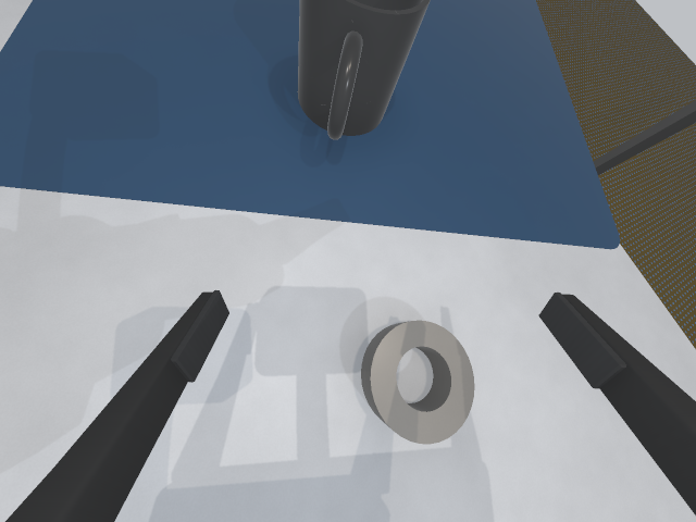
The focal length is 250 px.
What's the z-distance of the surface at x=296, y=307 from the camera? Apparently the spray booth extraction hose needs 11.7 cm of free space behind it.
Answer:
Maybe 14.9 cm.
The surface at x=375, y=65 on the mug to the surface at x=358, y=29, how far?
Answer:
It's about 2.2 cm.
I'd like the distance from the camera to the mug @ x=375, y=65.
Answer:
14.8 cm or so.
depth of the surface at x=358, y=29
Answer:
Roughly 13 cm from the viewpoint.
